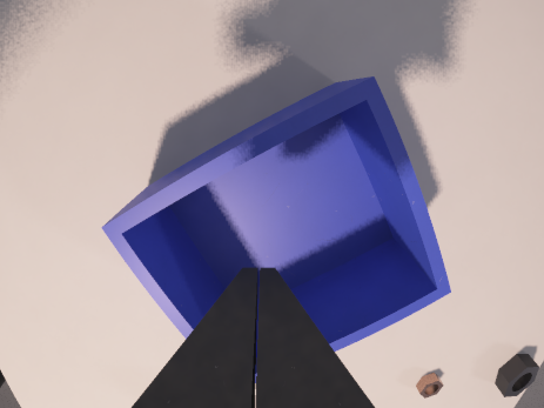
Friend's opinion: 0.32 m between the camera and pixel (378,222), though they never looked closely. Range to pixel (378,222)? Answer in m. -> 0.184 m.
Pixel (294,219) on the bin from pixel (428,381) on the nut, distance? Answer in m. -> 0.181 m.
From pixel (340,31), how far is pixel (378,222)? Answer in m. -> 0.106 m.
